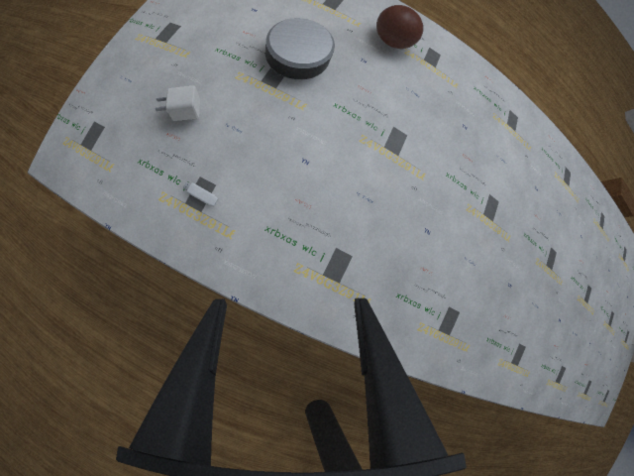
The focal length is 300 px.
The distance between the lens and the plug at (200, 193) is 0.309 m.
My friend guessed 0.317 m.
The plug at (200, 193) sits 0.309 m from the camera.
